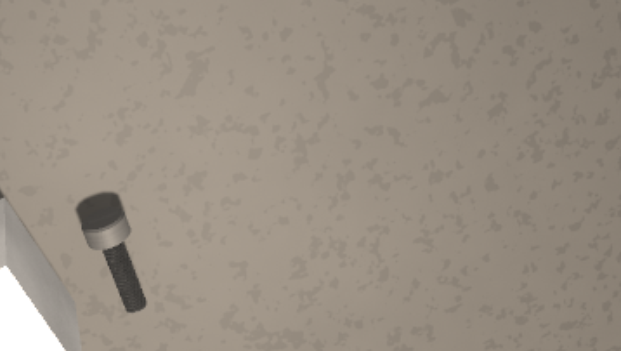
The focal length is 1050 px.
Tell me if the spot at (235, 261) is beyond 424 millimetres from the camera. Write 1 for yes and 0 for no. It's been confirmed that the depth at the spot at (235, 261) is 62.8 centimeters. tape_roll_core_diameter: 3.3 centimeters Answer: 1
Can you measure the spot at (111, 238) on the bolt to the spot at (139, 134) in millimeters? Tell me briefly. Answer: Straight line: 60 millimetres.
